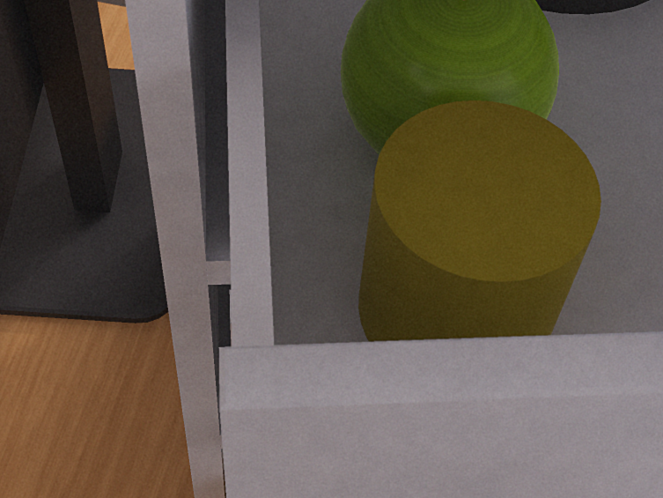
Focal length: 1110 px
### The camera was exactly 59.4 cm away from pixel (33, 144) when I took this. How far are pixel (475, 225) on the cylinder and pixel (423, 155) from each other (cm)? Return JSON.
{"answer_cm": 1.7}

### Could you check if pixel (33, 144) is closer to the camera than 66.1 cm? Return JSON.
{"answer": true}

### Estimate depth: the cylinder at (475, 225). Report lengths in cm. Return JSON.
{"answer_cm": 19.4}

